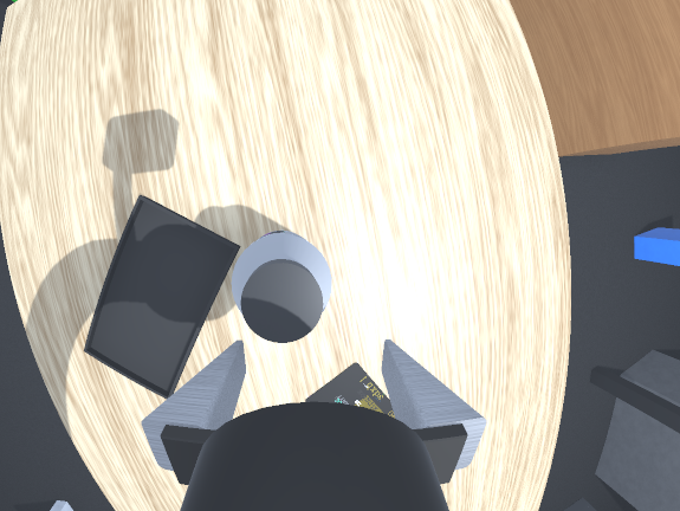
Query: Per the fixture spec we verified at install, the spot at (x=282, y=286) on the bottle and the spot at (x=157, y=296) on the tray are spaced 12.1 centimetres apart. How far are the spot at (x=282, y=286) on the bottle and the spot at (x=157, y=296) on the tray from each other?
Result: It comes to 12.1 centimetres.
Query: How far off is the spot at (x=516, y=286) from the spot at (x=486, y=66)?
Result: Straight line: 15.7 centimetres.
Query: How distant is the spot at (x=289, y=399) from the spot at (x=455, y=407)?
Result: Straight line: 14.6 centimetres.
